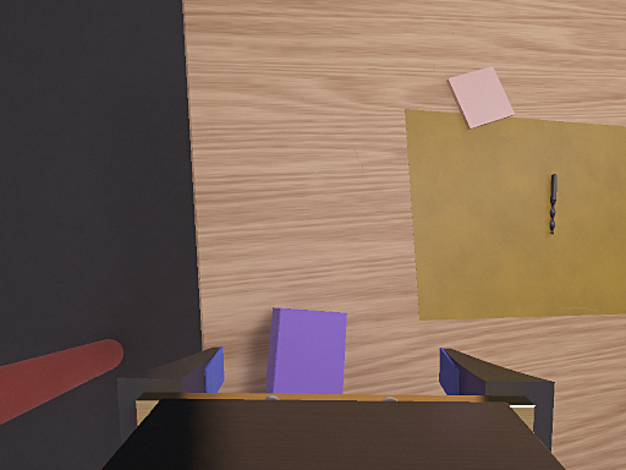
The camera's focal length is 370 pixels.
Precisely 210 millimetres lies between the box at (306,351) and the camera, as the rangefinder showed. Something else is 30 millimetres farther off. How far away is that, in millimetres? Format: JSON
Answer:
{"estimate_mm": 240}
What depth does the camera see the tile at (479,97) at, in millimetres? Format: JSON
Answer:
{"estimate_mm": 321}
